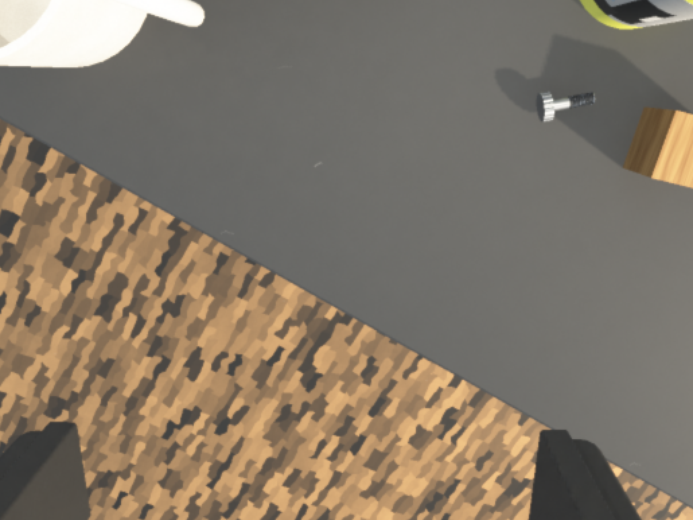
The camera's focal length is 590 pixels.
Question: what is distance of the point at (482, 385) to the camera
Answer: 34.5 centimeters from the camera.

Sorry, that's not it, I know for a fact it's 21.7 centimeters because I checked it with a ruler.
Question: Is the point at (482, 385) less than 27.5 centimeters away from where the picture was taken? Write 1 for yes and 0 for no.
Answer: 1

